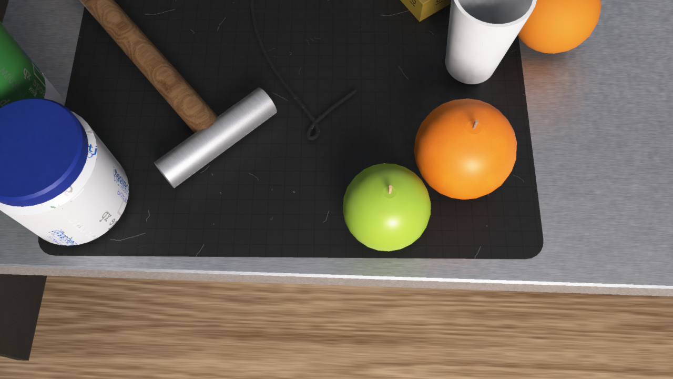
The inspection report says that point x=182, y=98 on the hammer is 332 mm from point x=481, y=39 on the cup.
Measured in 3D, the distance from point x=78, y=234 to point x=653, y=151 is 636 mm.
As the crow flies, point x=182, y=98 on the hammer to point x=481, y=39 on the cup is 332 mm.
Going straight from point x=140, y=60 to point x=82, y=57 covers 91 mm.
